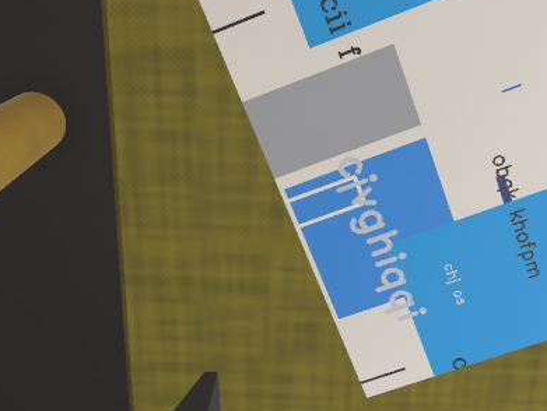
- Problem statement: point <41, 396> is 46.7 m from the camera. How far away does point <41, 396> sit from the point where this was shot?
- About 46.7 inches, going by the photo. Is 46.7 m a typo?
